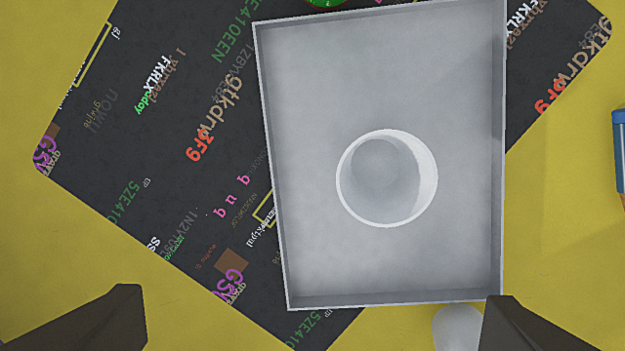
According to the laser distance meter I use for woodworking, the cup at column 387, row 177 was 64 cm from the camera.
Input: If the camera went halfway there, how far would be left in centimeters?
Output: 32
